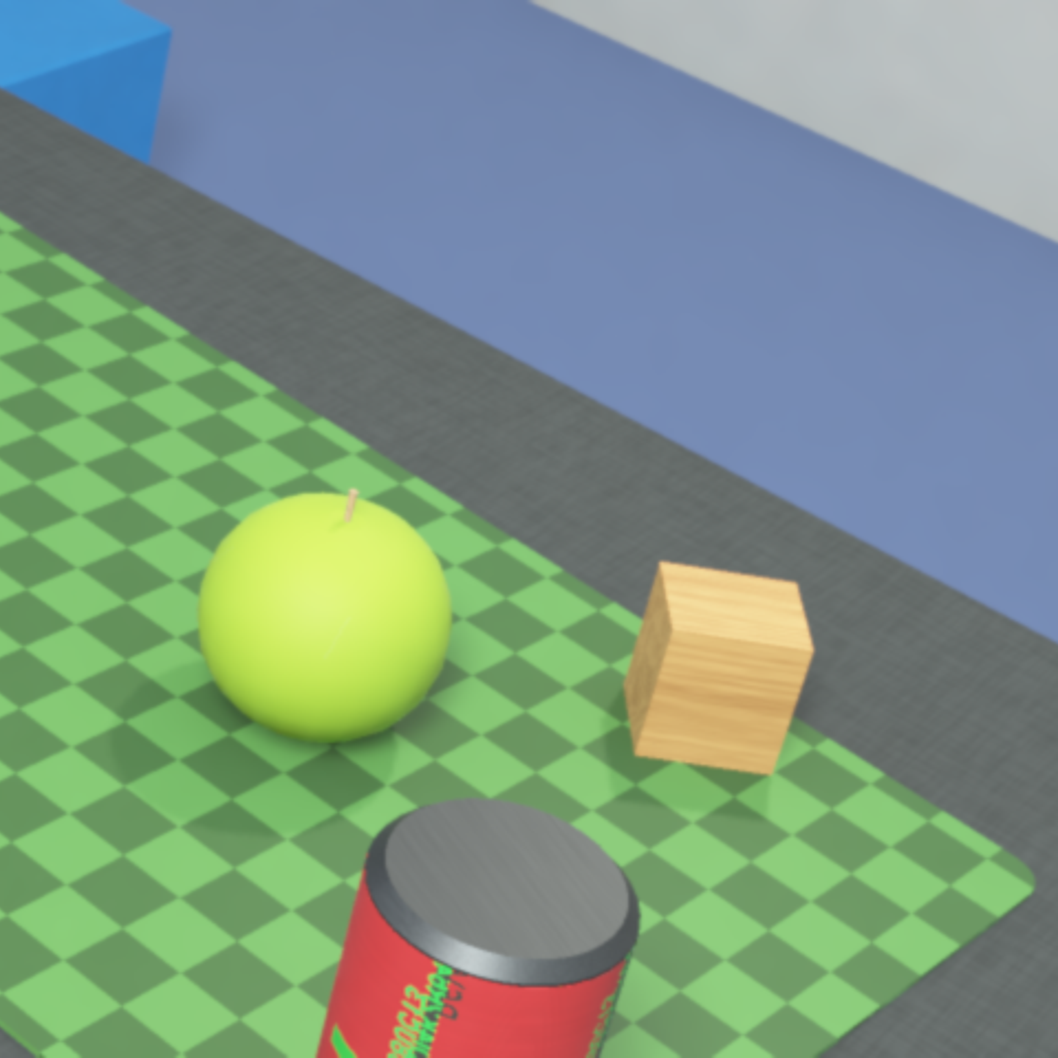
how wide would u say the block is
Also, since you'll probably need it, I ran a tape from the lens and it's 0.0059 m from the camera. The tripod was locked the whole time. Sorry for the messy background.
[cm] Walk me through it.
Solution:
0.0059 m can't be right, so I'll go by the picture.
Depth ≈ 98.1 cm
Edges: (633, 656), (801, 682)
Apparent size = √((801 − 633)² + (682 − 656)²) = 170 px
Focal length ≈ 3080 px
Real size = depth × apparent size / focal length = 98.1 × 170 / 3080 = 5.4 cm
